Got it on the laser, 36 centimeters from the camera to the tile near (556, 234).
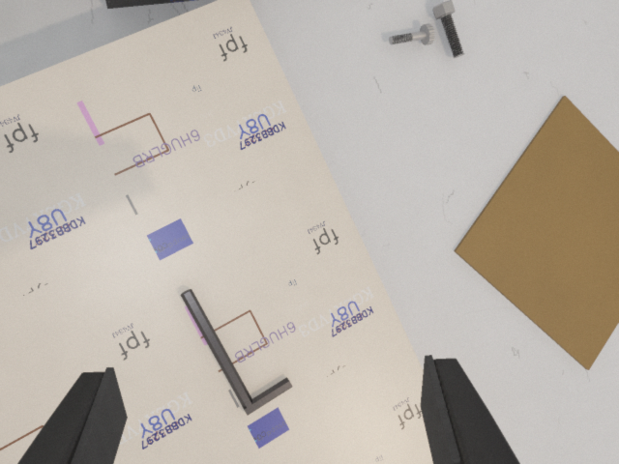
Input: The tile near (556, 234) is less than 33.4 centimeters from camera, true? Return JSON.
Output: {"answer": false}
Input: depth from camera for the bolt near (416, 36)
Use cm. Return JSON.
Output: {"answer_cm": 32.5}
